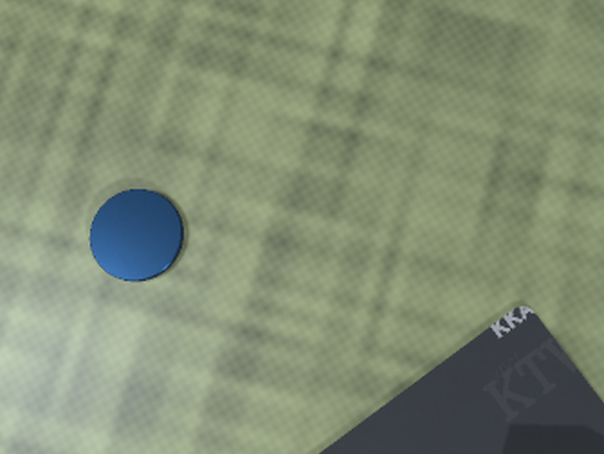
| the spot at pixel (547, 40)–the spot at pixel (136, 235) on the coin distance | 10.1 cm |
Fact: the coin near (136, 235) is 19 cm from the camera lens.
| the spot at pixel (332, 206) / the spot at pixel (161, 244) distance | 4.1 cm |
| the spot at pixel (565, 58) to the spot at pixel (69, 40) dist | 12.4 cm |
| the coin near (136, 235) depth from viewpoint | 19 cm |
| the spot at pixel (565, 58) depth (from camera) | 18.2 cm |
